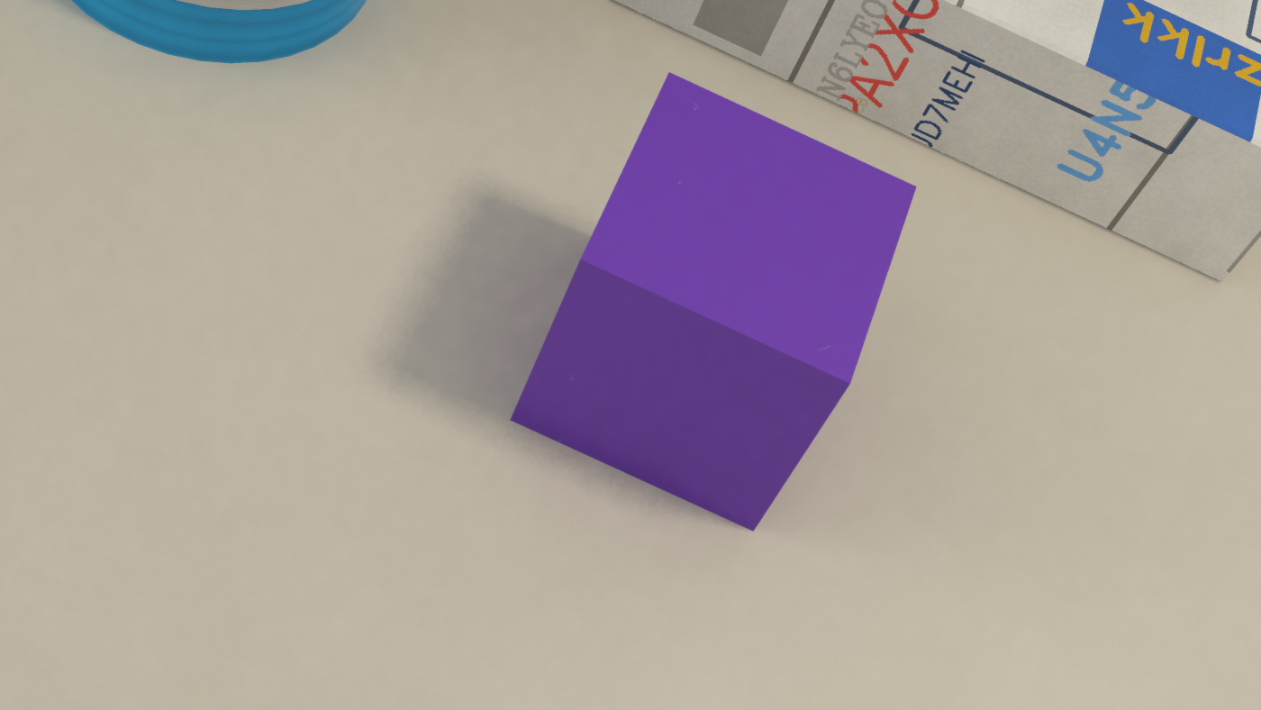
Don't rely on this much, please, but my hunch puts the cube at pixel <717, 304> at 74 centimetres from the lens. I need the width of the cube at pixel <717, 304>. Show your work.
Depth: about 34.0 cm
Edge pixels: (587, 245), (855, 368)
Apparent size = sqrt((855 - 587)^2 + (368 - 245)^2) = 295 px
Focal length: about 2090 px
Actual size = depth * apparent size / focal length = 34.0 * 295 / 2090 = 4.8 cm
